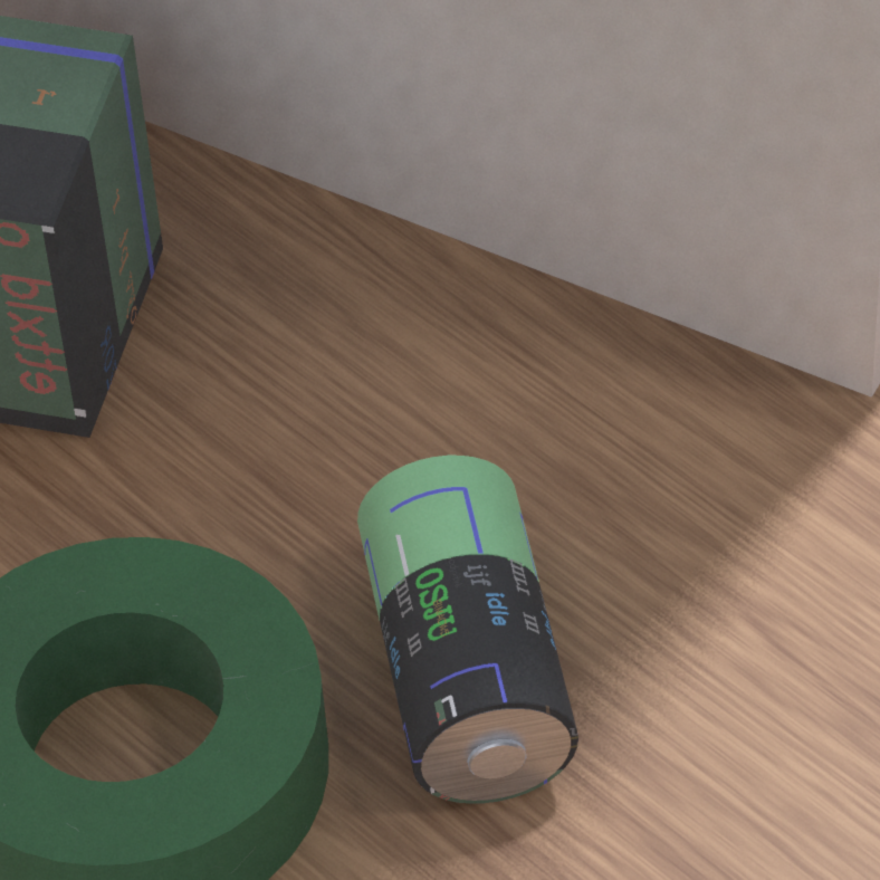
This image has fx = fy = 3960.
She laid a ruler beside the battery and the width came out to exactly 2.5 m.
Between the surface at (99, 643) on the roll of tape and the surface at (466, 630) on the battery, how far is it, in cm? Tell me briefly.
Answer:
Roughly 6.1 centimeters.
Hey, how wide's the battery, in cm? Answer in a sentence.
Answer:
Roughly 2.5 centimeters. The 2.5 m figure must have the wrong number or unit.
